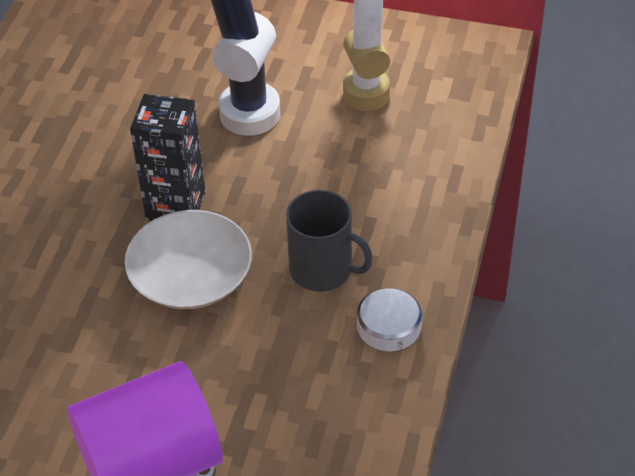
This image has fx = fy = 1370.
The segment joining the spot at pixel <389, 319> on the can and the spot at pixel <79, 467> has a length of 43 centimeters.
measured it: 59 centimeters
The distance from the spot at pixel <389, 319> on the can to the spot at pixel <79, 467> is 59 centimeters.
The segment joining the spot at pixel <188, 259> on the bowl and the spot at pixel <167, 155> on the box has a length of 21 centimeters.
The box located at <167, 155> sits 250 centimeters from the camera.
